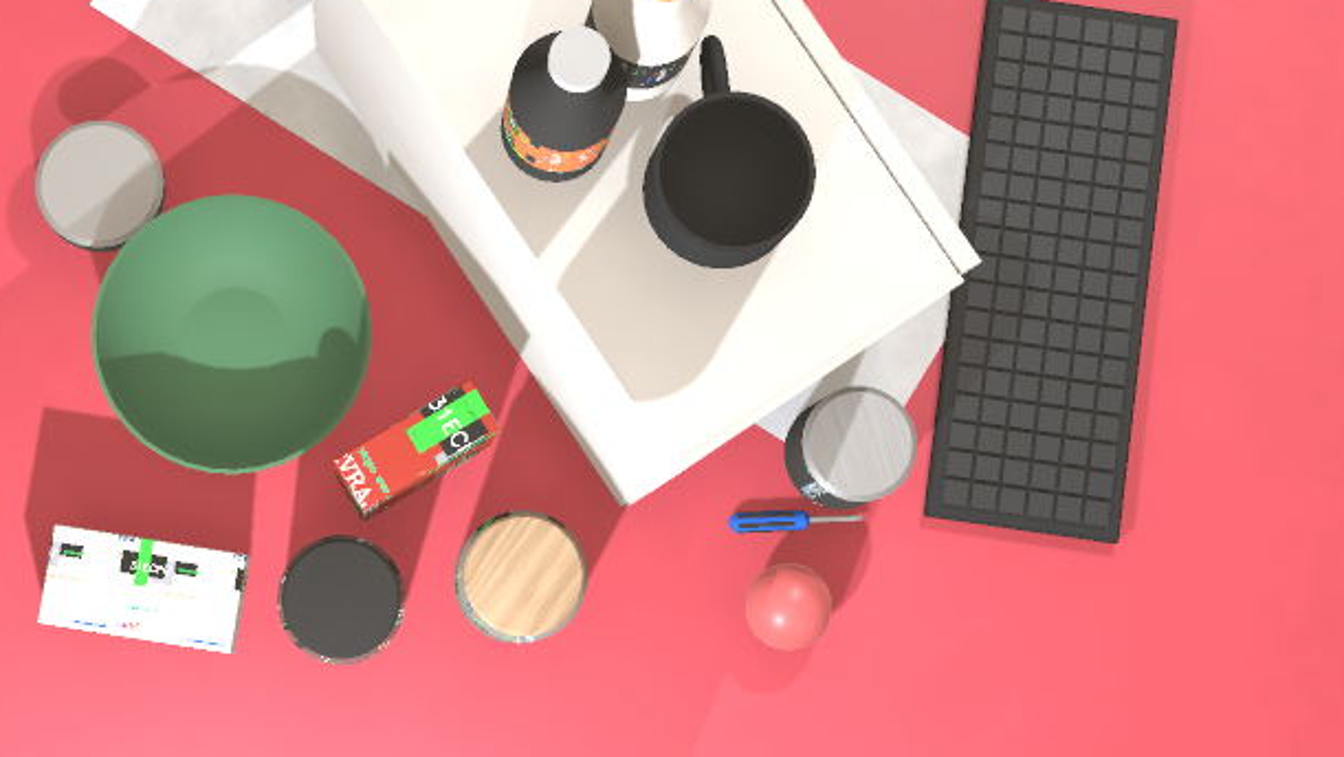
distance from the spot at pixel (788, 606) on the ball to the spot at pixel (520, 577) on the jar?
Roughly 0.19 meters

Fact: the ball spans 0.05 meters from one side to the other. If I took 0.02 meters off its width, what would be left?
0.03 meters

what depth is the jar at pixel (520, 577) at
Roughly 2.08 meters

